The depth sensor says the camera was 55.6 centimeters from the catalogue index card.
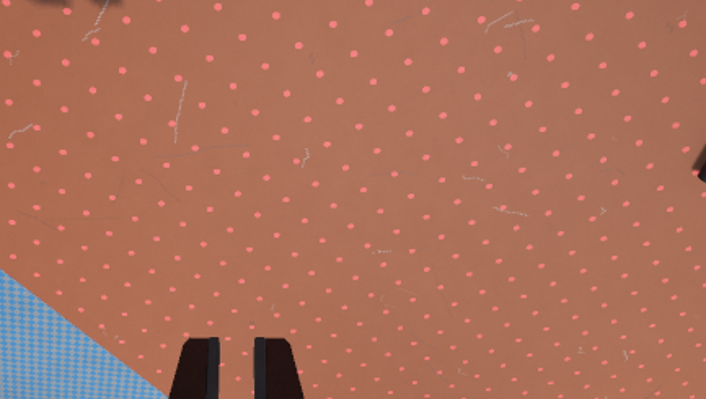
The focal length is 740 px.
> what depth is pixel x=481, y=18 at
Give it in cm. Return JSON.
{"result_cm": 17.1}
